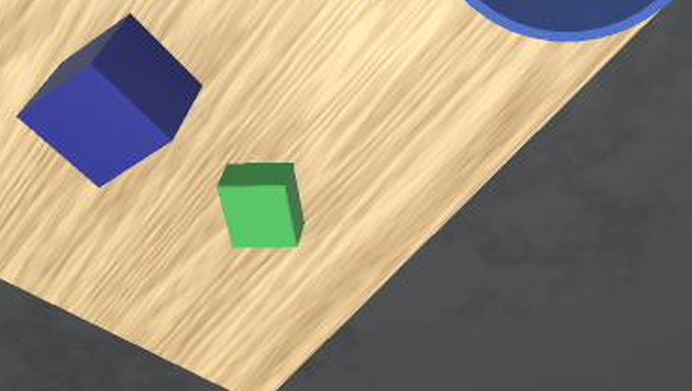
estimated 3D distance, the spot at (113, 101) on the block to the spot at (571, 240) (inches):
8
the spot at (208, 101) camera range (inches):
15.5
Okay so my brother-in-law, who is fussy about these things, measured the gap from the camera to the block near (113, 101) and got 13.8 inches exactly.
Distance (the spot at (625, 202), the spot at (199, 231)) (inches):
7.6
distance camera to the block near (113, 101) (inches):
13.8
